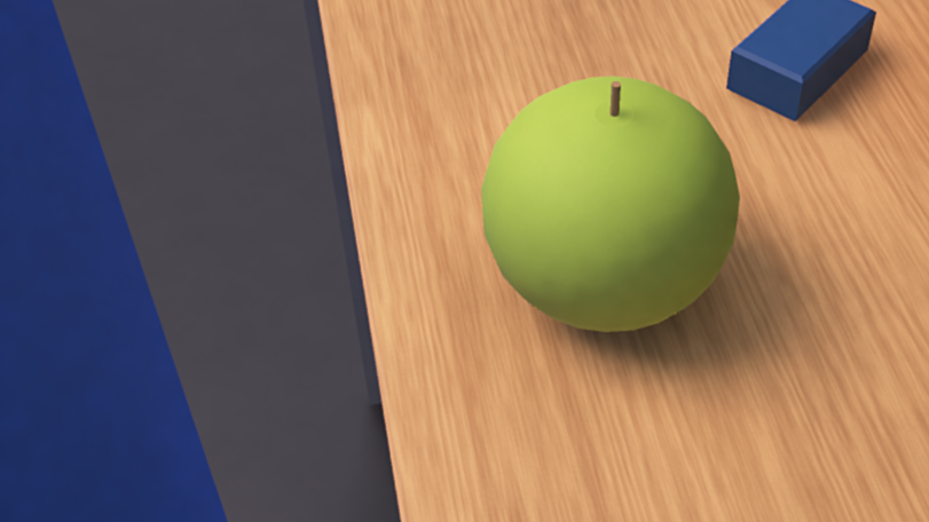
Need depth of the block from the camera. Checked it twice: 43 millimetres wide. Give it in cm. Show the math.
Actual span ≈ 4.3 cm (your figure)
Endpoints: (769, 18), (833, 82)
Apparent span = √((833 - 769)² + (82 - 18)²) = 91 px
Focal length ≈ 1300 px
Distance from the camera = focal length · actual span / apparent span = 1300 · 4.3 / 91 = 61.4 cm
